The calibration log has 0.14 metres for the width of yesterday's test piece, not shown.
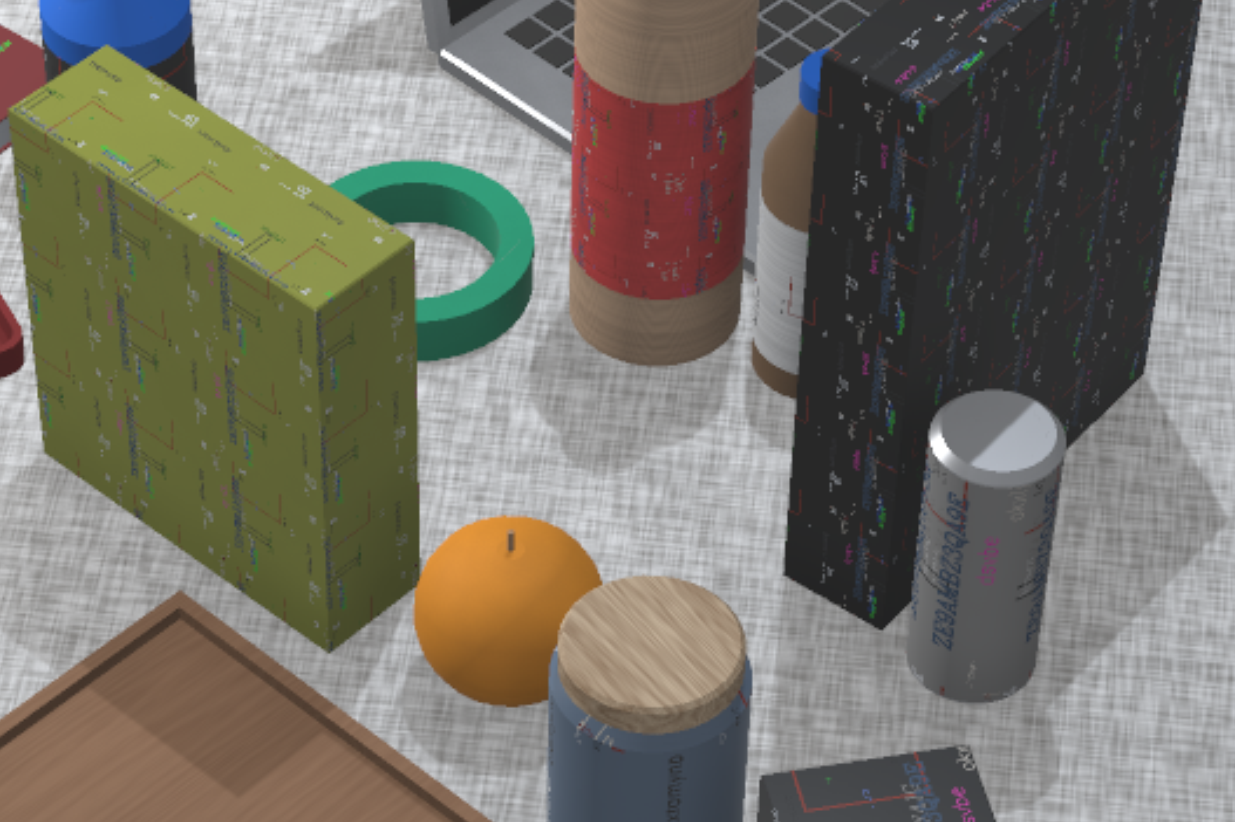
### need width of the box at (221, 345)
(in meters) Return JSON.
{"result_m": 0.2}

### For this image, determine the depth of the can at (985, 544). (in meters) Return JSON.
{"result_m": 1.7}

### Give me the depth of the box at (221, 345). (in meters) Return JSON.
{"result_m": 1.72}

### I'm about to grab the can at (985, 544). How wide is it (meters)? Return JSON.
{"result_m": 0.05}

